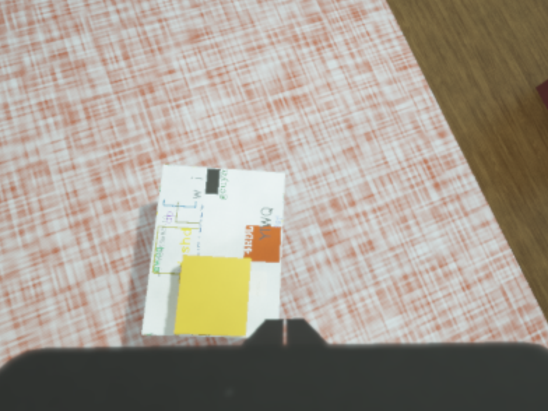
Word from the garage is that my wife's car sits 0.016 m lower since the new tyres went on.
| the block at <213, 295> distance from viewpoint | 0.225 m |
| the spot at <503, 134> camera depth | 1.174 m |
